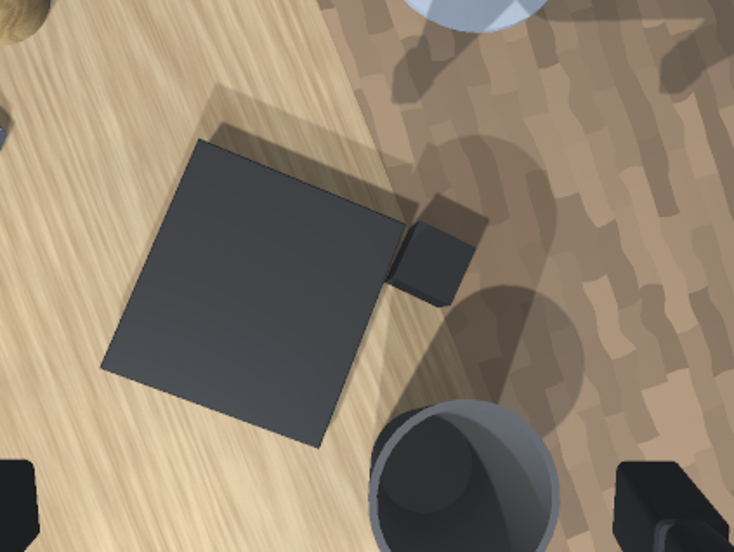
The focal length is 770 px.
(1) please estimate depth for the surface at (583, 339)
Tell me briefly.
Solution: Close to 0.358 m.
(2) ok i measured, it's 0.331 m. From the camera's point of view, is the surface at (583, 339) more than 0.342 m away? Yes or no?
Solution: no
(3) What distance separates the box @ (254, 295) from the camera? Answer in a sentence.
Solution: That's 0.297 m.
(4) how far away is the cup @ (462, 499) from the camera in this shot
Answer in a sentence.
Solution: The depth is 0.312 m.
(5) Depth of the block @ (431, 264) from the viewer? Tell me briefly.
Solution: Depth: 0.3 m.
